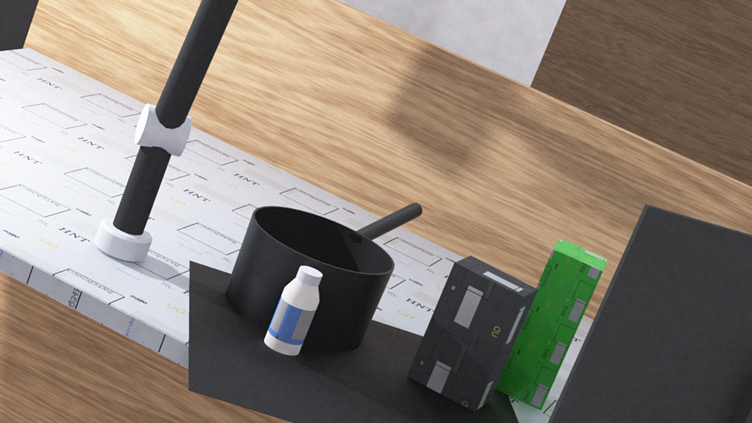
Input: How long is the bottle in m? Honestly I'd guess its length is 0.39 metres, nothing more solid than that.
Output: 0.11 metres
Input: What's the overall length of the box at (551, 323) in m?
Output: 0.22 metres
